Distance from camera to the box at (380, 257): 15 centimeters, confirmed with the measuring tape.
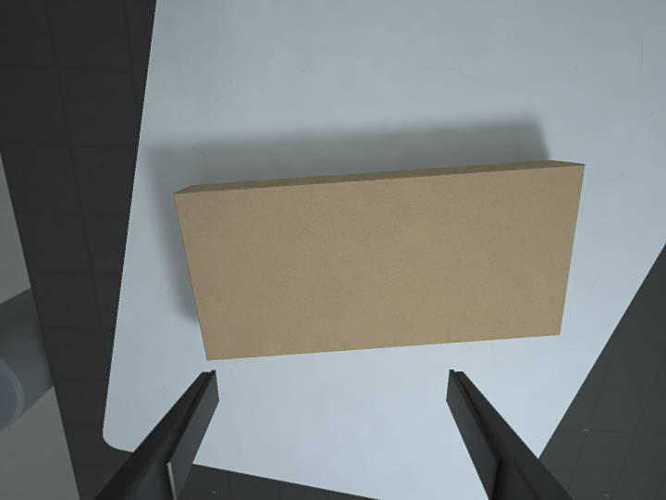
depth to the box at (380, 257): 15 centimeters
